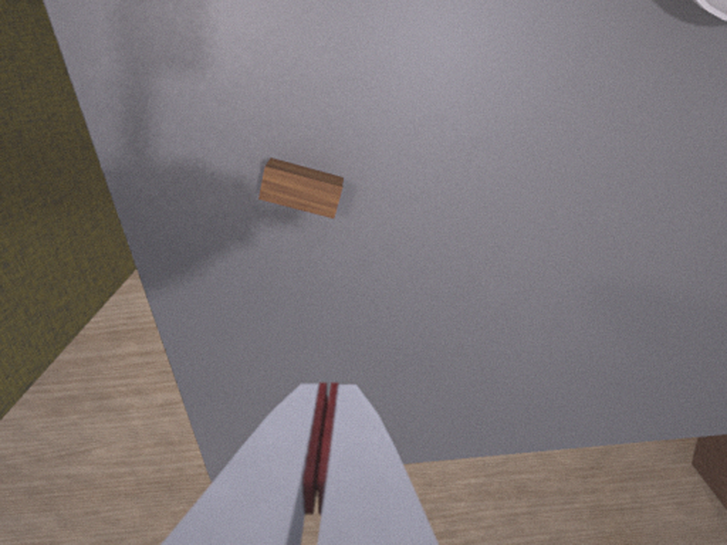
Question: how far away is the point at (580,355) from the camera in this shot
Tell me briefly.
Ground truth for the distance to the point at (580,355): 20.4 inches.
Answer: It's 20.4 inches.

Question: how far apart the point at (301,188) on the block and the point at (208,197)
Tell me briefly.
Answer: Straight line: 3.6 inches.

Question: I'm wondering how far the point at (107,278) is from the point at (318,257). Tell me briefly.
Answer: 32 inches

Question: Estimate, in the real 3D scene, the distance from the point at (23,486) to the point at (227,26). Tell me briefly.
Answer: It comes to 73 inches.

